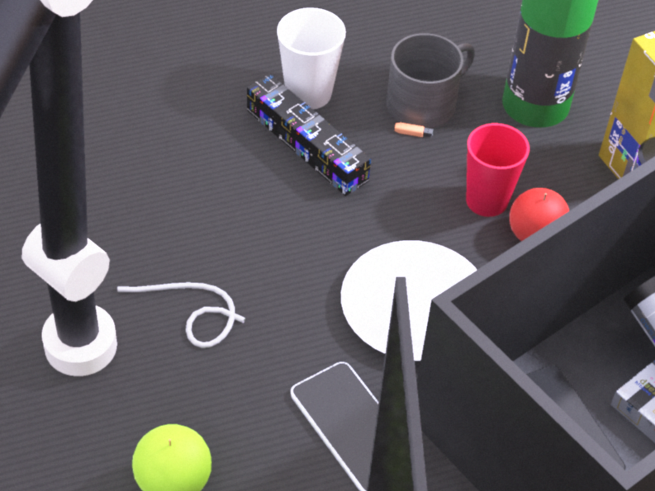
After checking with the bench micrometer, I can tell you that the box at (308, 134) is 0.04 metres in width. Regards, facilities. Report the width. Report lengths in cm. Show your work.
True size = 4.0 cm, as given
No estimate is needed, so the answer is 4.0 cm.
